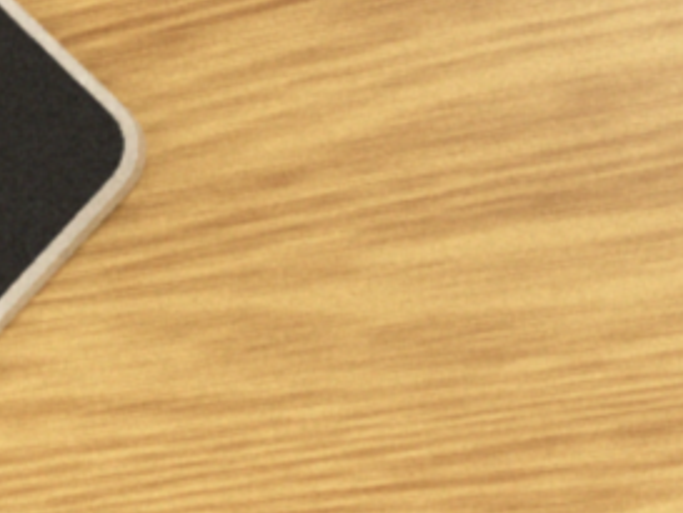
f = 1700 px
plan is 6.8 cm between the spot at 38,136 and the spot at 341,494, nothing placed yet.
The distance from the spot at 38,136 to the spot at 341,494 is 8.2 cm.
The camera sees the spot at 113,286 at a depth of 30.2 cm.
